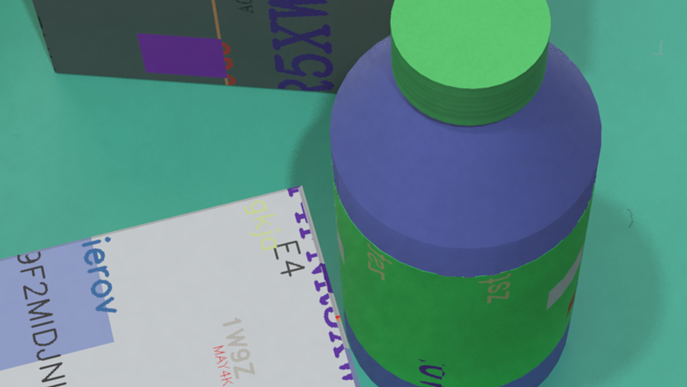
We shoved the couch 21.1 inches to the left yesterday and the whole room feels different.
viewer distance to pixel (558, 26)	19.2 inches
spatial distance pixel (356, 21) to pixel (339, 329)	7.7 inches
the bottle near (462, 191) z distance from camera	13.9 inches
